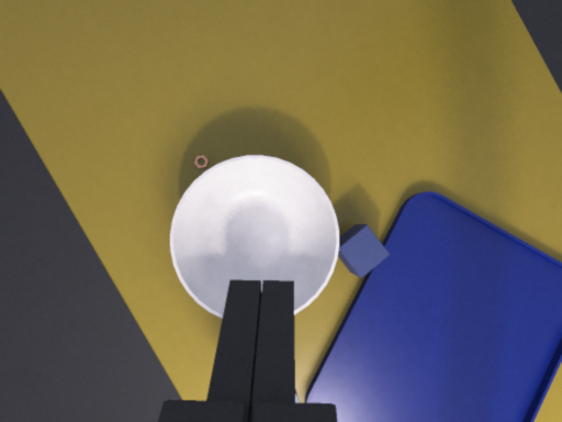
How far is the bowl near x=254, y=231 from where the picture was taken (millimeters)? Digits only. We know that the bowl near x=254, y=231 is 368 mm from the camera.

368

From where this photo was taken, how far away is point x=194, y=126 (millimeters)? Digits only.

369

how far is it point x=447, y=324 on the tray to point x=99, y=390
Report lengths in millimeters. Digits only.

1249

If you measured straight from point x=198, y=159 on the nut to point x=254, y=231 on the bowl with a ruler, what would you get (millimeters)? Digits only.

97

